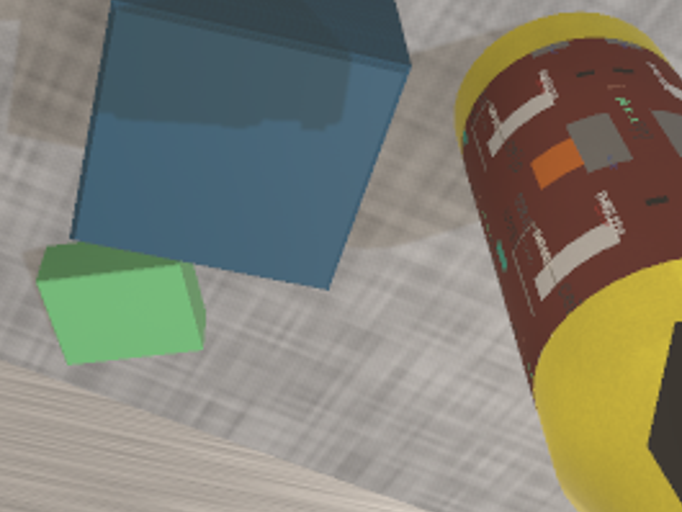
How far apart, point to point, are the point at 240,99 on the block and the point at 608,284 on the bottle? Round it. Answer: roughly 0.08 metres
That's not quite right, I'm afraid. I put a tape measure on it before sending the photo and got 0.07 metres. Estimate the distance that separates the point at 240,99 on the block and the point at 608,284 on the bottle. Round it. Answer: 0.07 metres
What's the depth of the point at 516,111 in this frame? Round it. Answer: roughly 0.21 metres
